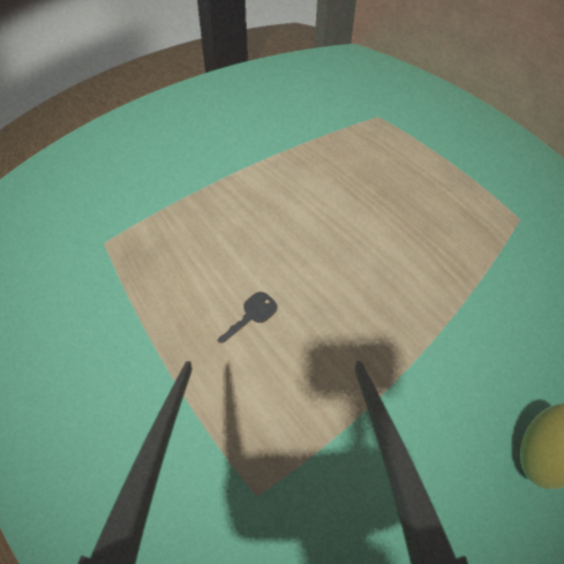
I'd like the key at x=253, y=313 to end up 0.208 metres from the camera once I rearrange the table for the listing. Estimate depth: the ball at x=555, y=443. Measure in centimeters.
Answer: 11.9 cm
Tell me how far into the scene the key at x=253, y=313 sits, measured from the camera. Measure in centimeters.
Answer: 21.8 cm
